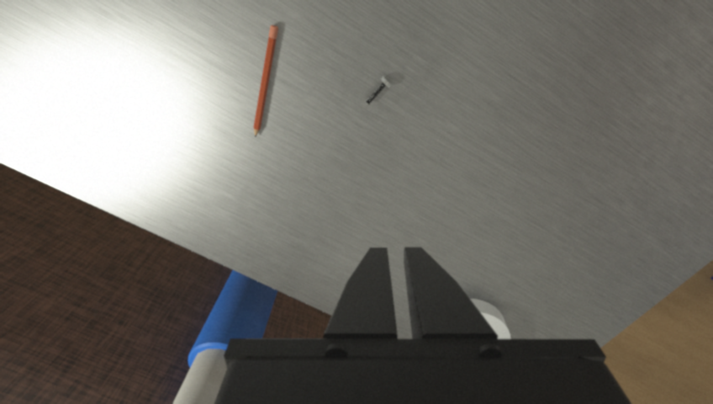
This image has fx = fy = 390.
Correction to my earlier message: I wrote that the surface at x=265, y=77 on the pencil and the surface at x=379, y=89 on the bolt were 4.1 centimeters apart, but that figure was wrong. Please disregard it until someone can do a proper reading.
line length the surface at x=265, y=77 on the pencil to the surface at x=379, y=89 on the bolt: 11.1 centimeters
